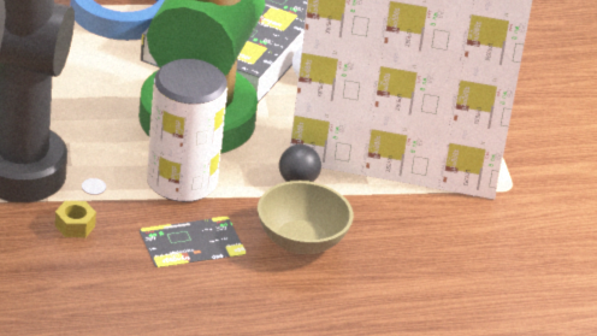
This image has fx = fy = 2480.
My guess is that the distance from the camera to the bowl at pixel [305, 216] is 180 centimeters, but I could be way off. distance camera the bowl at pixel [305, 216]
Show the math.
True span ≈ 8.4 cm
Edge pixels: (259, 217), (352, 217)
Span in pixels = 352 - 259 = 93 px
Distance = focal length × true span / span in pixels = 2480 × 8.4 / 93 = 224.0 cm
